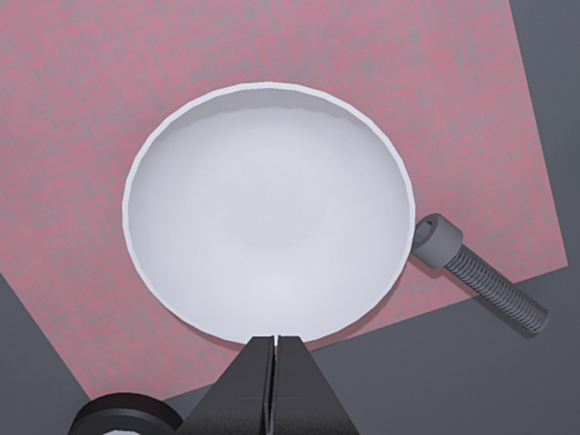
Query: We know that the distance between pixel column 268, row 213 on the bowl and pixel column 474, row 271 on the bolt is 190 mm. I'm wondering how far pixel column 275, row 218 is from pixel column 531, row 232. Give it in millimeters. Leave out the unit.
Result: 237
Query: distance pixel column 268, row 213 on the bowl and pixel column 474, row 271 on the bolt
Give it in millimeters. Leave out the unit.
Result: 190
